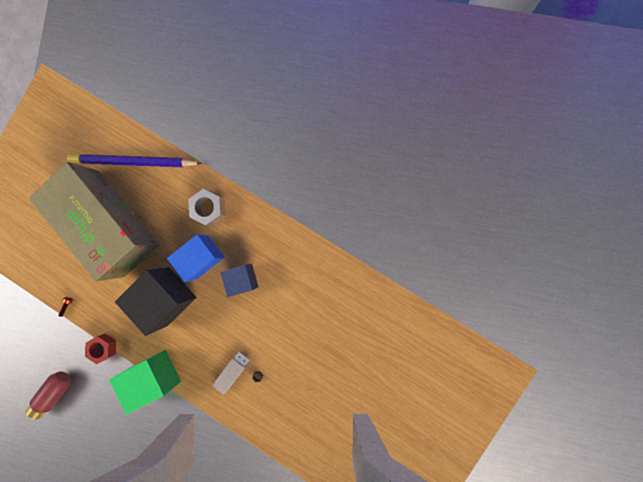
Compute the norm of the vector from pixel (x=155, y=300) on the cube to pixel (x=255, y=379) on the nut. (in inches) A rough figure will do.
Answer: 5
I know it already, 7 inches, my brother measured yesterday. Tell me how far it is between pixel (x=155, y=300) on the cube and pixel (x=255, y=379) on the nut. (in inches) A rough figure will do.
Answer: 7
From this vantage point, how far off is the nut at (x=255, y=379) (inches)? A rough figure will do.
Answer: 21
